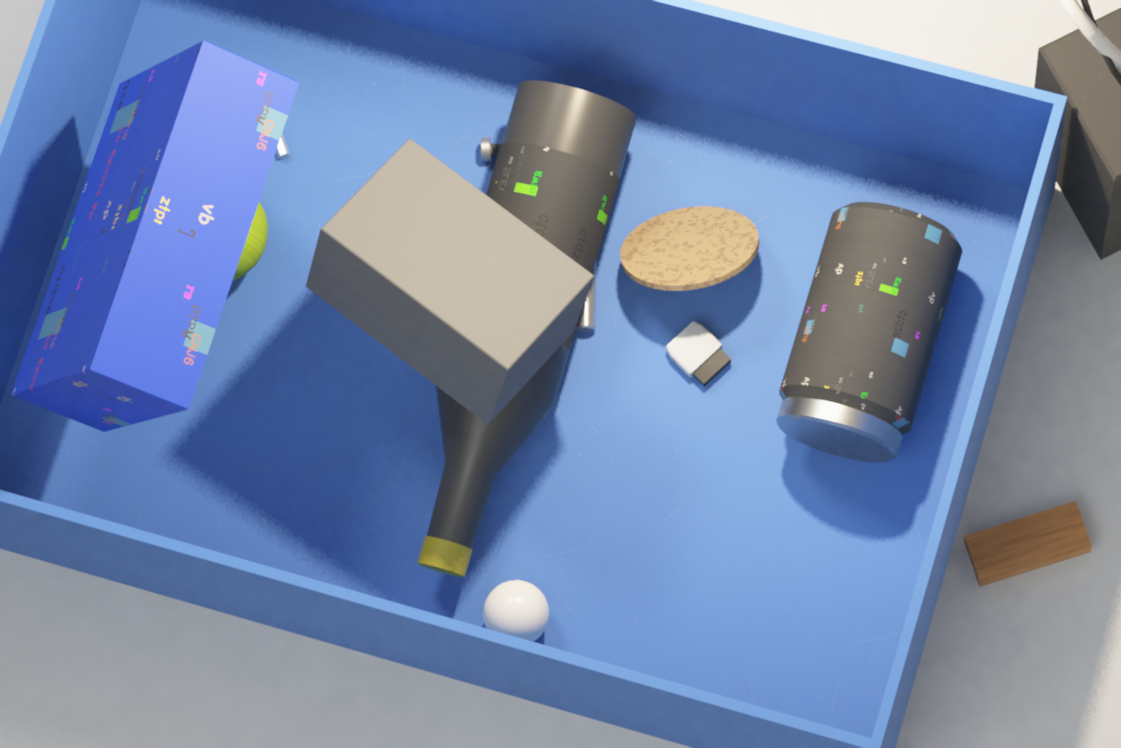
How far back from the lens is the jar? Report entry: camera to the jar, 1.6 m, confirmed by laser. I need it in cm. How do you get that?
Depth: about 160.0 cm (as stated)
No estimate is needed, so the answer is 160.0 cm.
